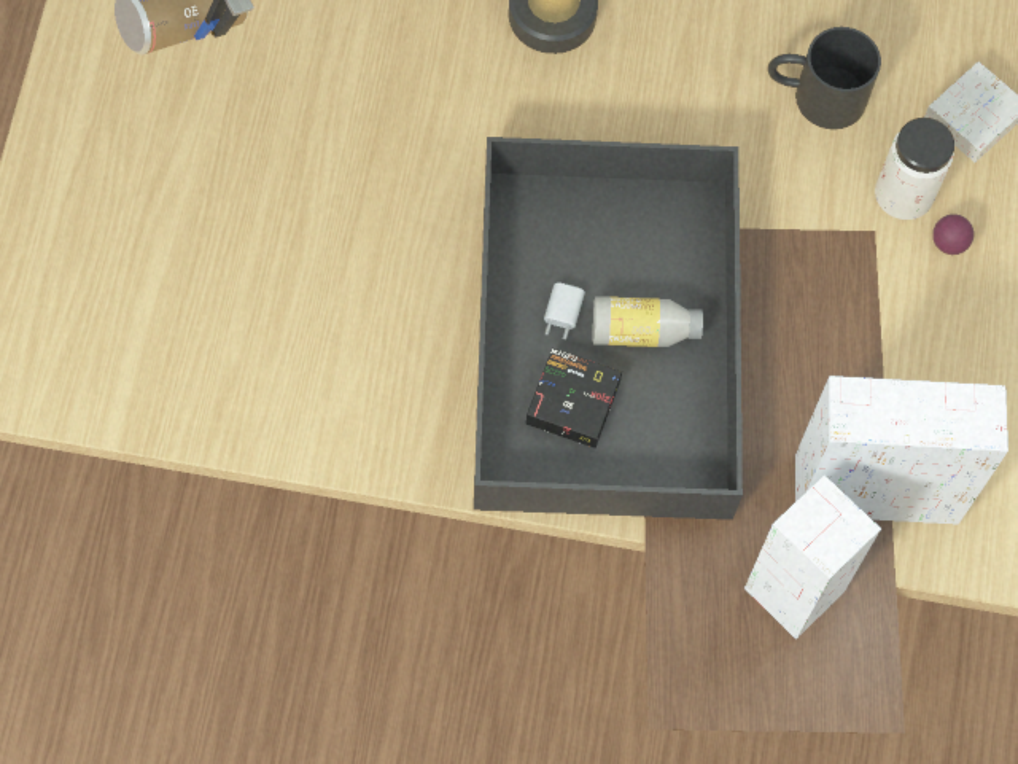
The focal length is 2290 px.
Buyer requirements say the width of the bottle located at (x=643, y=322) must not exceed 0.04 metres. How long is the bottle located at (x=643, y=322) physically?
0.11 metres
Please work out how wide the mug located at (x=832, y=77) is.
0.11 metres
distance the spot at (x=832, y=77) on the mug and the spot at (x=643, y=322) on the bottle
0.38 metres
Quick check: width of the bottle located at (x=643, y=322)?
0.05 metres
